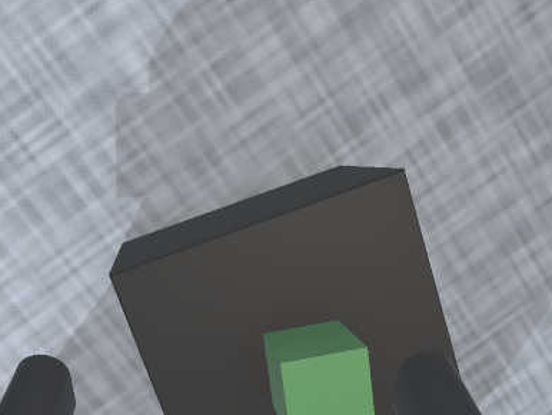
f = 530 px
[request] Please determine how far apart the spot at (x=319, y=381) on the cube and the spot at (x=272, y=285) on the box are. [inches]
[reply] about 1.5 inches
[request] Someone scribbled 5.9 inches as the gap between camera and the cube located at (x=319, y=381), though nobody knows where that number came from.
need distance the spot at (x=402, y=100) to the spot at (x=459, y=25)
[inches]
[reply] about 1.7 inches
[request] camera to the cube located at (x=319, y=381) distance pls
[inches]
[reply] about 6.4 inches
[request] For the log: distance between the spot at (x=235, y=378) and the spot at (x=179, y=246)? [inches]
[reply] about 2 inches
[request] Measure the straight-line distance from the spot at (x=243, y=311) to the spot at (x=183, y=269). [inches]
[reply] about 1 inch
